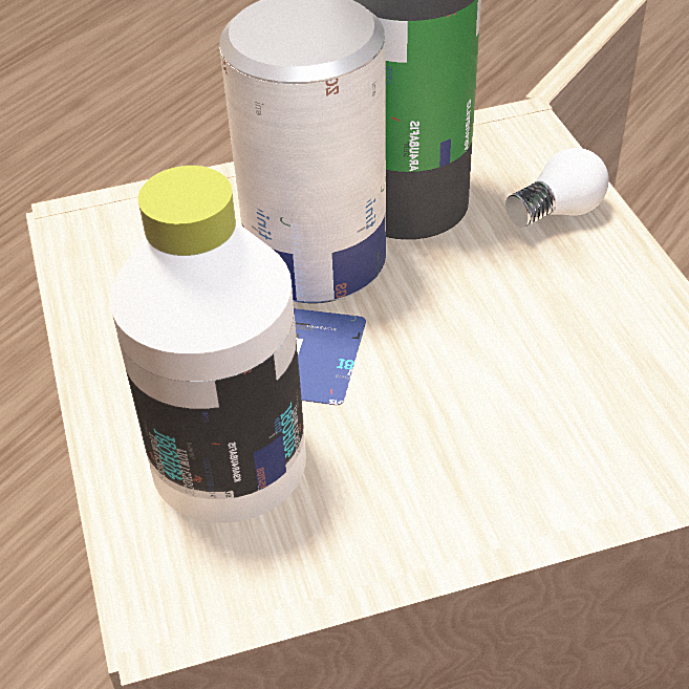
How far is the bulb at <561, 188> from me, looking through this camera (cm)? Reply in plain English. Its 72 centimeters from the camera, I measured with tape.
Seen from the camera, the bulb at <561, 188> lies at a depth of 72 centimeters.
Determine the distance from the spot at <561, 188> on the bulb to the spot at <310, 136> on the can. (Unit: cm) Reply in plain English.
The segment joining the spot at <561, 188> on the bulb and the spot at <310, 136> on the can has a length of 19.3 centimeters.
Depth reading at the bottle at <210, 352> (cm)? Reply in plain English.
The depth of the bottle at <210, 352> is 49.5 centimeters.
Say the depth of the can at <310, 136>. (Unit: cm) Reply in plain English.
Relative to the camera, the can at <310, 136> sits at a depth of 60.6 centimeters.
